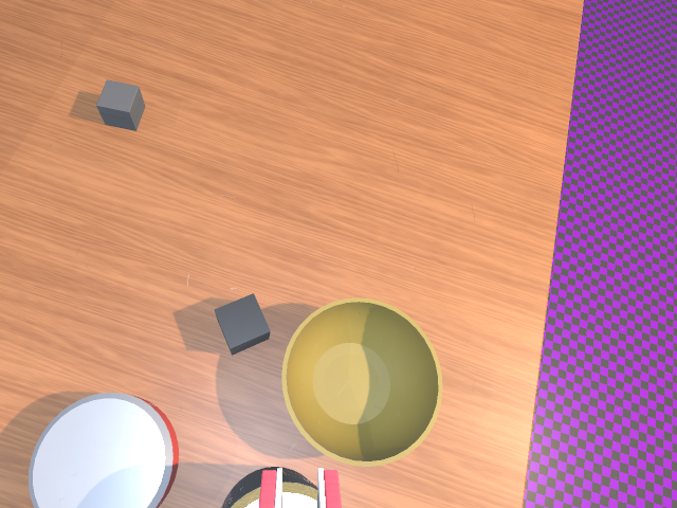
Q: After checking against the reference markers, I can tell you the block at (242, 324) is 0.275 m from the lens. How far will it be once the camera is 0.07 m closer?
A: It works out to 0.205 m.
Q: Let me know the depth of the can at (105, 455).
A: That's 0.234 m.
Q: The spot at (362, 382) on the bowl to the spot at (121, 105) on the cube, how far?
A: It comes to 0.251 m.
